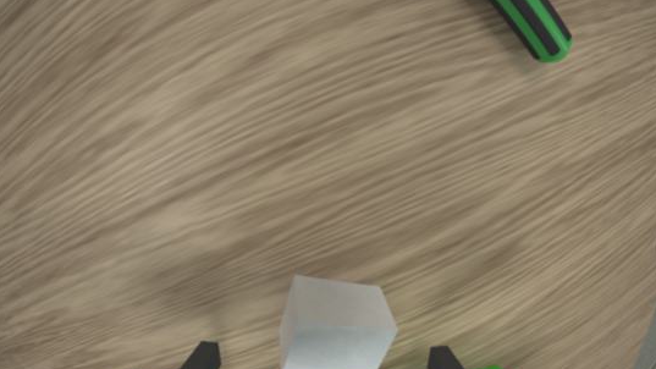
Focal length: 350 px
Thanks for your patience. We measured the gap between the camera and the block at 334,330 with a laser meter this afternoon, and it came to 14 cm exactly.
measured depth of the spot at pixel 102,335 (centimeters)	16.7
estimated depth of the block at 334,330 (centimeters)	14
